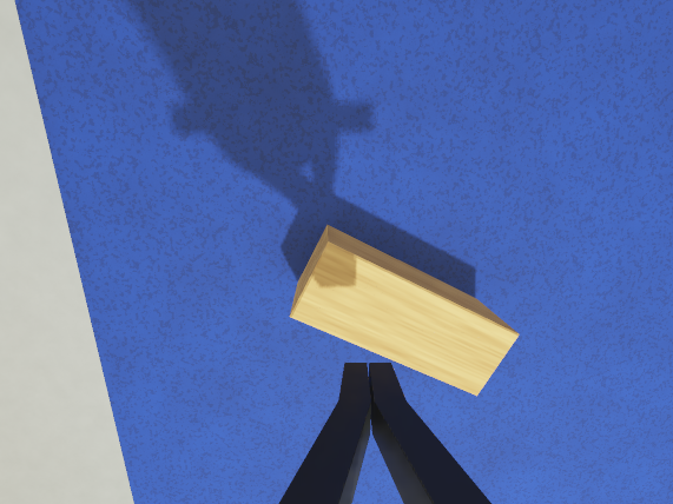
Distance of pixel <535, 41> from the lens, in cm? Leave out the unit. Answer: 18.5
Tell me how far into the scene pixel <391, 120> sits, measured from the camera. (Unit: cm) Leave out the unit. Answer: 19.5
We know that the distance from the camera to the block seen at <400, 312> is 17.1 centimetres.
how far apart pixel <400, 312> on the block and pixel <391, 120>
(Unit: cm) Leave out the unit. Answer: 12.7
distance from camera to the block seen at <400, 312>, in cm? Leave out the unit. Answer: 17.1
